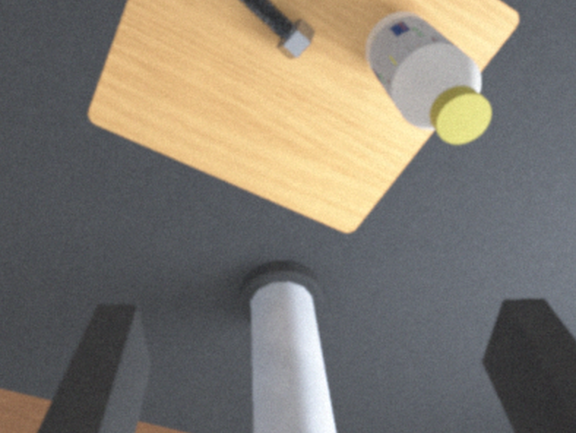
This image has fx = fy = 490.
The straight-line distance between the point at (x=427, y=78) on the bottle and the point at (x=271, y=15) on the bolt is 0.128 metres.
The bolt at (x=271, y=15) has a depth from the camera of 0.356 metres.
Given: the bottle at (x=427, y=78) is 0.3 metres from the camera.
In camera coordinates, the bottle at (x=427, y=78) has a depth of 0.3 metres.
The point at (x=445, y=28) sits 0.395 metres from the camera.
